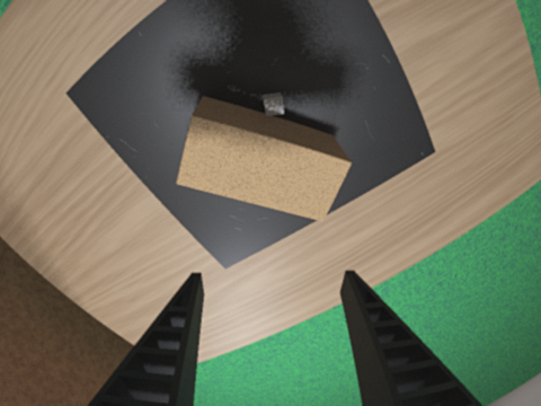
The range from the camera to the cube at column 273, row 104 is 297 millimetres.
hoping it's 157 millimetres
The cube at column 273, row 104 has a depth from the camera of 297 millimetres.
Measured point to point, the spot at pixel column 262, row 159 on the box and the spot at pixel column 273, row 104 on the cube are 65 millimetres apart.
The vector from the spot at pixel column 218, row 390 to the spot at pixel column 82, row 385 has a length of 1594 millimetres.
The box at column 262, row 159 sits 269 millimetres from the camera.
